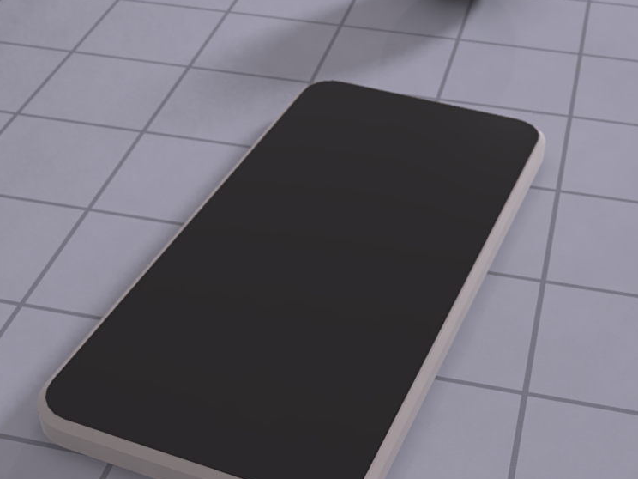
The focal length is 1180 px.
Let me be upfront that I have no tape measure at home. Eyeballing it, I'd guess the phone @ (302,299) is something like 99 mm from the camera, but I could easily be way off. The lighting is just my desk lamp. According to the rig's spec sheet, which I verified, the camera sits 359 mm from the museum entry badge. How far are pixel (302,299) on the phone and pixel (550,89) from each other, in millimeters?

137

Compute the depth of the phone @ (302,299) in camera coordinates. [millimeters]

278

